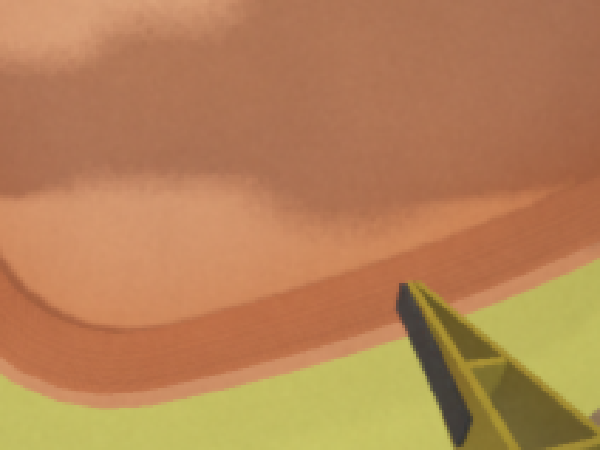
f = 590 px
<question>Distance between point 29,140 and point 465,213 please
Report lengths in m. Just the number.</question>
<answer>0.117</answer>
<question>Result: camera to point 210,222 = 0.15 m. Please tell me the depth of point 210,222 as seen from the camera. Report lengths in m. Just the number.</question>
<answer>0.15</answer>
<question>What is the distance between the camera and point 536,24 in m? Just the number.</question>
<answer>0.134</answer>
